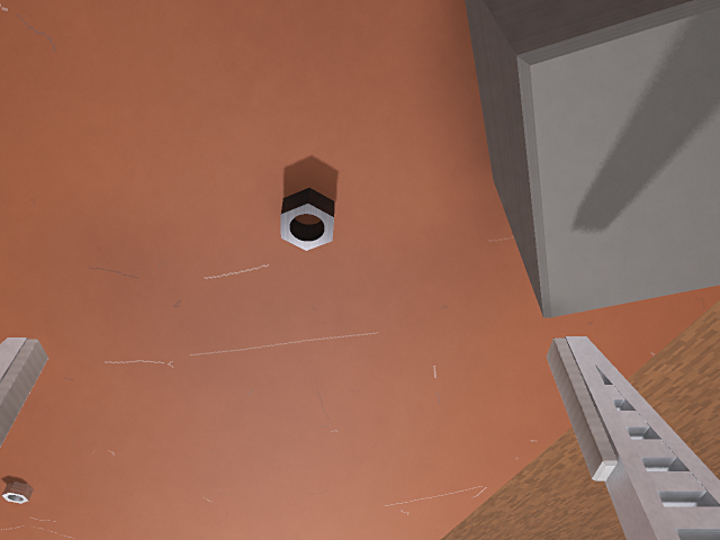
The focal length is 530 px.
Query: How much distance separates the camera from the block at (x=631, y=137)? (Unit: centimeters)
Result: 8.7cm.
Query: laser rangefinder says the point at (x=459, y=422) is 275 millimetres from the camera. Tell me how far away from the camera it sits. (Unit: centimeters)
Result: 27.5cm.
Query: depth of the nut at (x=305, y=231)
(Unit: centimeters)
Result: 18.1cm.
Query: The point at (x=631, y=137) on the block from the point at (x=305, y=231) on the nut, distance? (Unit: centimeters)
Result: 10.9cm.
